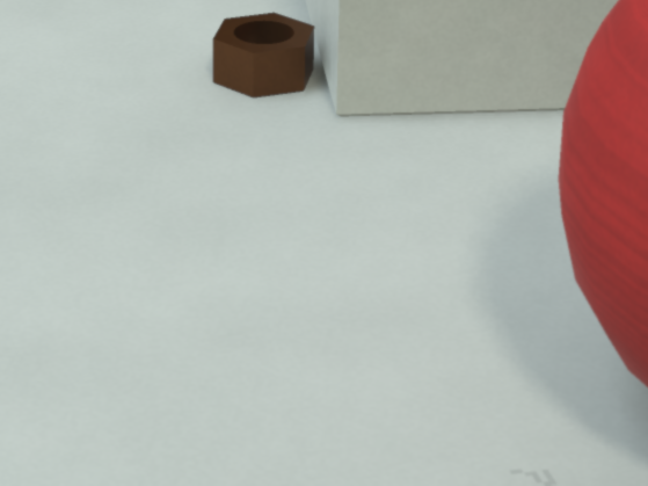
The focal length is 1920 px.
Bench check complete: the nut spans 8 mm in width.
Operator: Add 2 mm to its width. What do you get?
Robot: 10 mm
